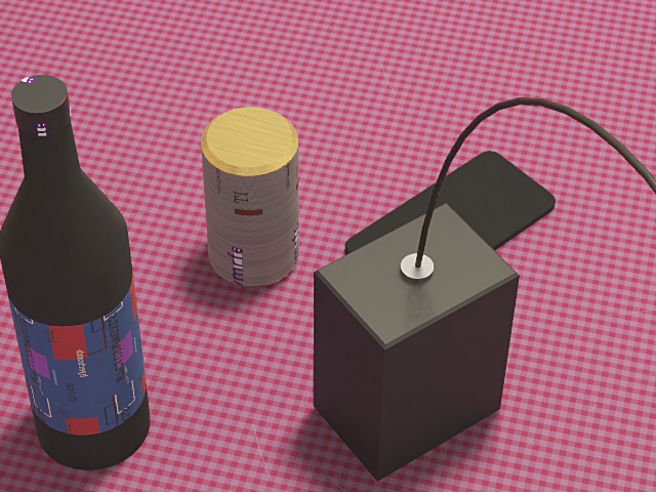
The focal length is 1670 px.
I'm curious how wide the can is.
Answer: 6.4 cm.
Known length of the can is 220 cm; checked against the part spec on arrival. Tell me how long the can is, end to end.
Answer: That 220 cm doesn't fit this picture. I'd estimate 13.2 cm.
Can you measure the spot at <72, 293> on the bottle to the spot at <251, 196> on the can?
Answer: 19.9 cm.
